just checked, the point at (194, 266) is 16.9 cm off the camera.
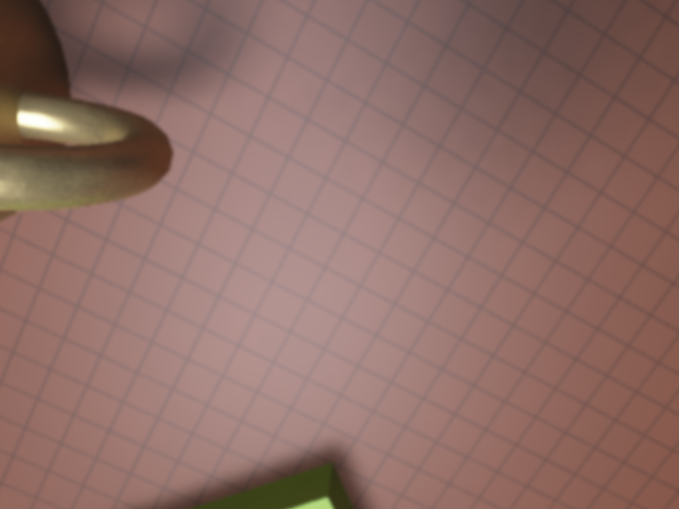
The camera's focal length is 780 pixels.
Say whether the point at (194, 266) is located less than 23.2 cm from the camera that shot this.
Yep.
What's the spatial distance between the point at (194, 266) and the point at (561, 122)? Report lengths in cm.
8.1 cm.
